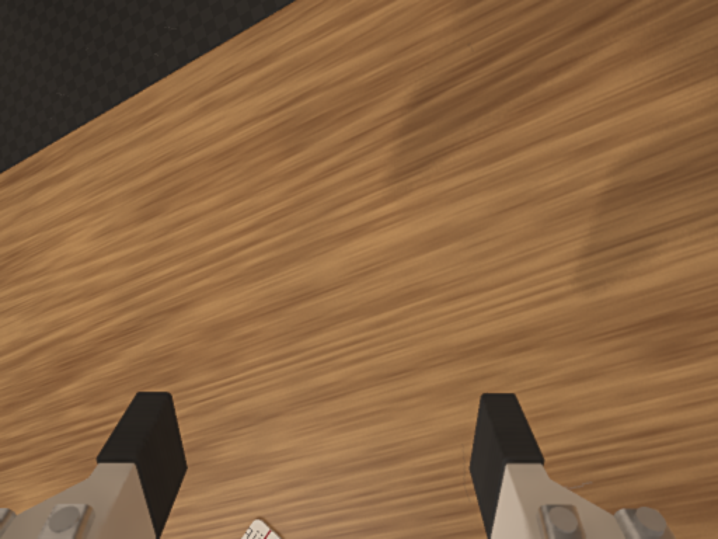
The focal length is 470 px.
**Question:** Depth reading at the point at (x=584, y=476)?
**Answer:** 148 millimeters

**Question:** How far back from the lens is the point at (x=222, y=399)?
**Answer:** 190 millimeters

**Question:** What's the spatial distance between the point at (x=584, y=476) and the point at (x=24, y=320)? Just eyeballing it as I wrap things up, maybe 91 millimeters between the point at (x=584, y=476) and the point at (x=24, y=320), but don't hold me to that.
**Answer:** 249 millimeters

